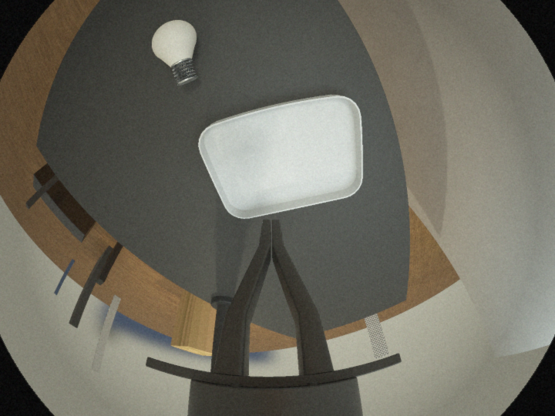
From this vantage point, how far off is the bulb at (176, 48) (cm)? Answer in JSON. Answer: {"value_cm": 12.6}
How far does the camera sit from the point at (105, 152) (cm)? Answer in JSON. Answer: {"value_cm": 22.2}
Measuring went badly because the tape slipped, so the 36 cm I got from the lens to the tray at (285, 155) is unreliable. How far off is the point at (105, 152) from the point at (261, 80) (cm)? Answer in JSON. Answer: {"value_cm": 28.4}
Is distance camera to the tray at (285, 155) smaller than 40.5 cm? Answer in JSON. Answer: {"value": true}
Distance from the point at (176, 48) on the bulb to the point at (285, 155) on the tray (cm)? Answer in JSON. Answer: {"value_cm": 19.4}
